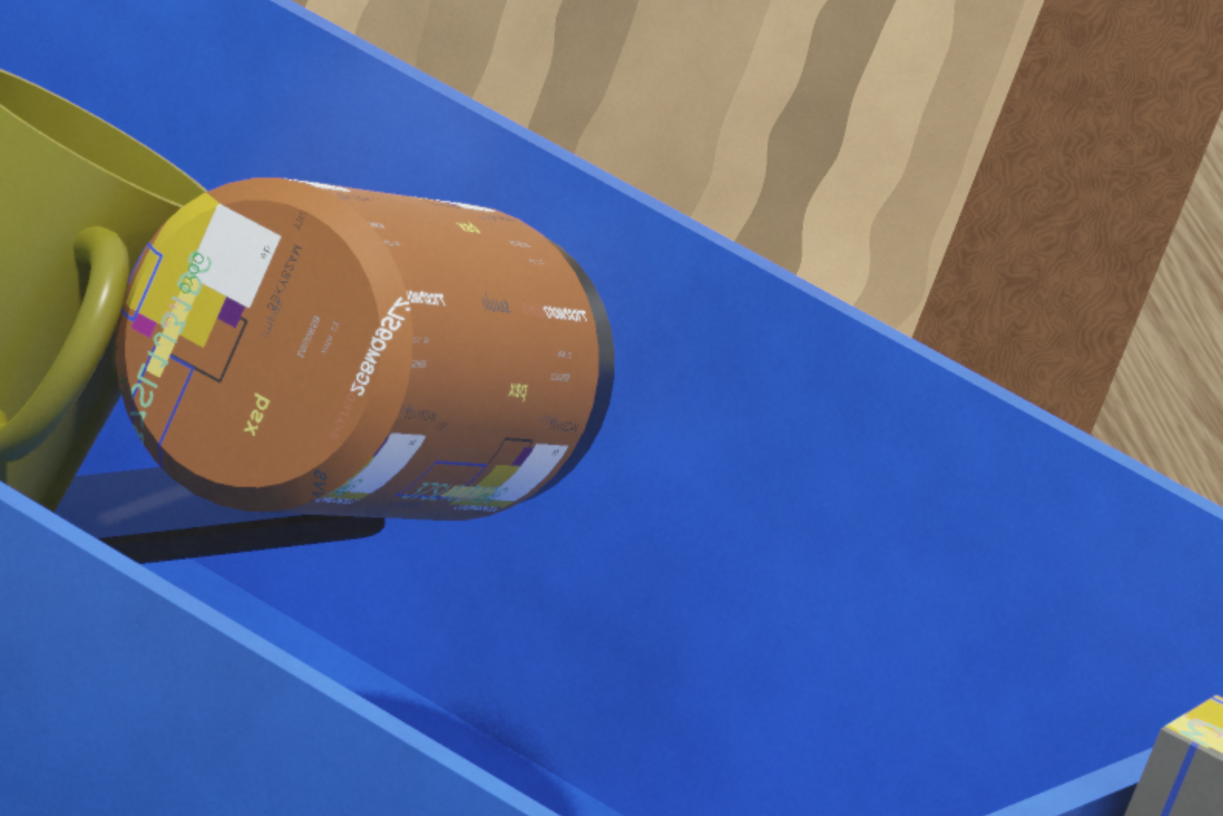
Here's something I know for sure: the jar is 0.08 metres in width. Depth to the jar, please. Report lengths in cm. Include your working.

Actual span = 8.0 cm, as given
Edge pixels: (357, 515), (373, 192)
Span in the image = √((373 − 357)² + (515 − 192)²) = 323 px
Focal length ≈ 7020 px
Distance from the camera = focal length × actual span ÷ span in the image = 7020 × 8.0 ÷ 323 = 173.9 cm
